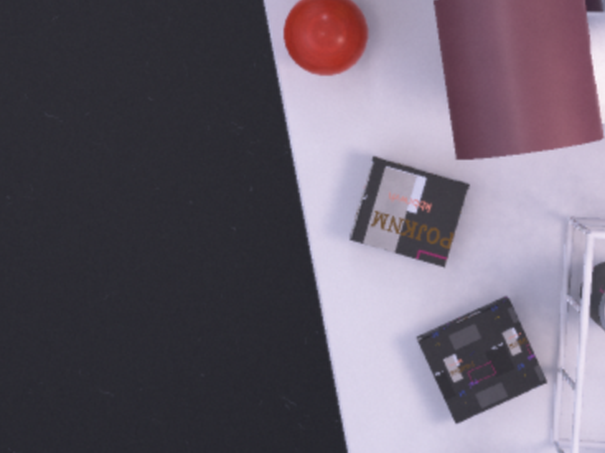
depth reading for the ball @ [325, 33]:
6 ft
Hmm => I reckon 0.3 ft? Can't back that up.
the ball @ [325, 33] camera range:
6 ft
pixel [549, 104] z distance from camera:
4.9 ft
